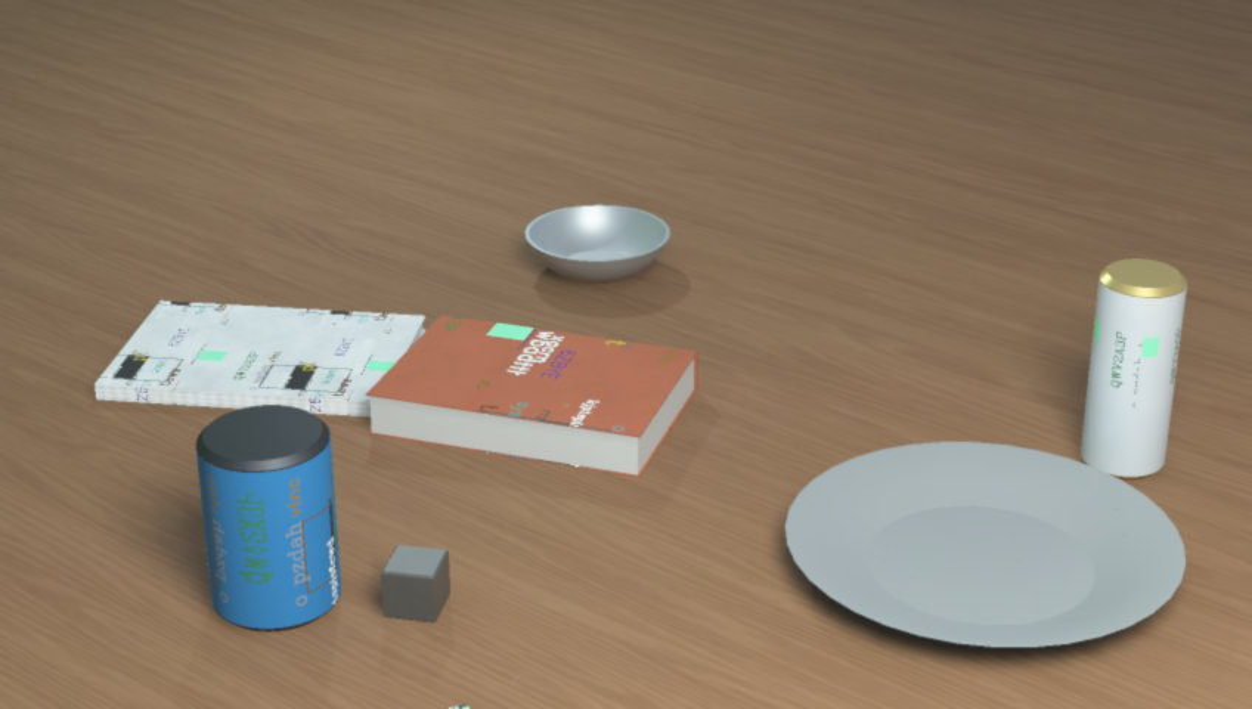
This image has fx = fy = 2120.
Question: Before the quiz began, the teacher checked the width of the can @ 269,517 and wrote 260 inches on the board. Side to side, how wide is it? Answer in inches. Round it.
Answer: That 260 inches doesn't fit this picture. I'd estimate 3 inches.

